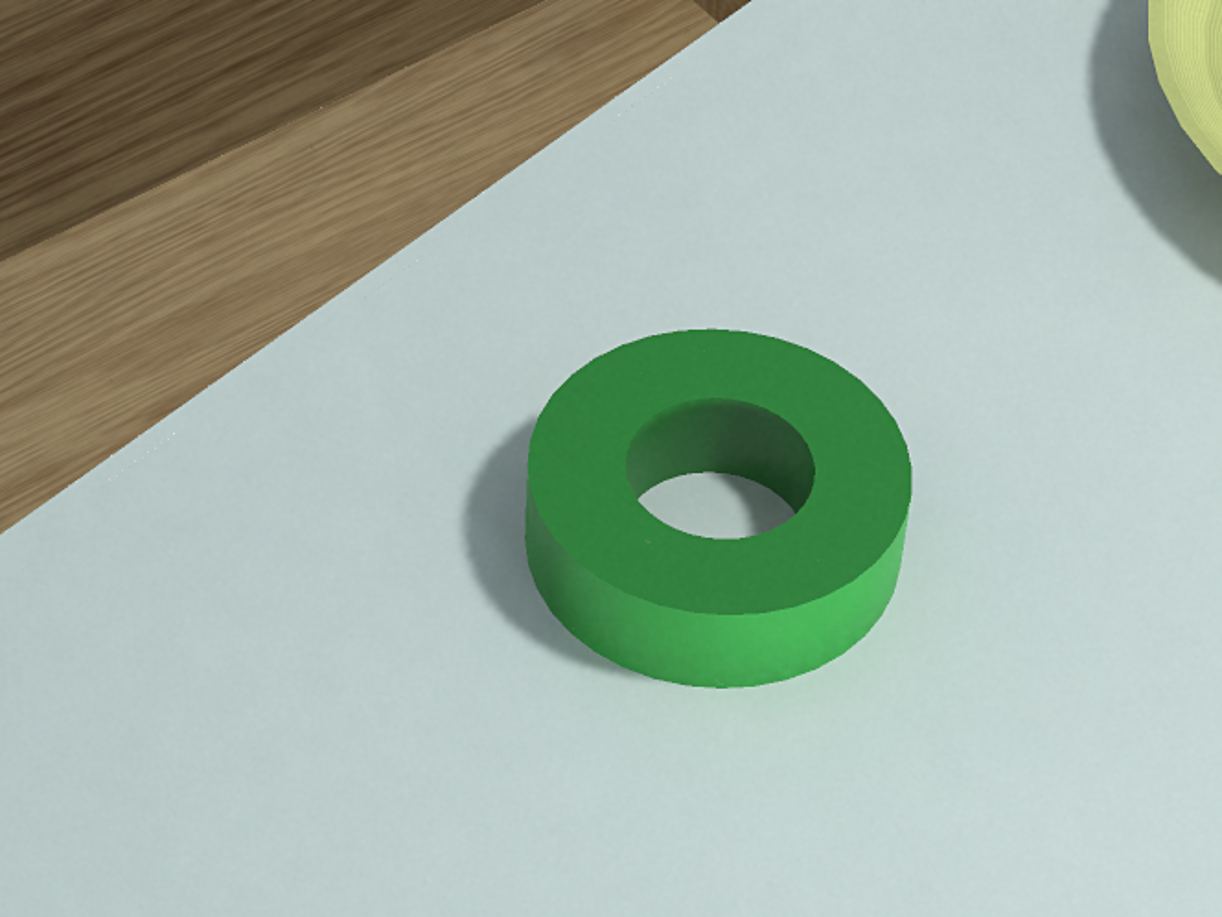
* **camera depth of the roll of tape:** 597mm
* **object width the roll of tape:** 63mm
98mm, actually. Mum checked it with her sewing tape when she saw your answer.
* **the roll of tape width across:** 98mm
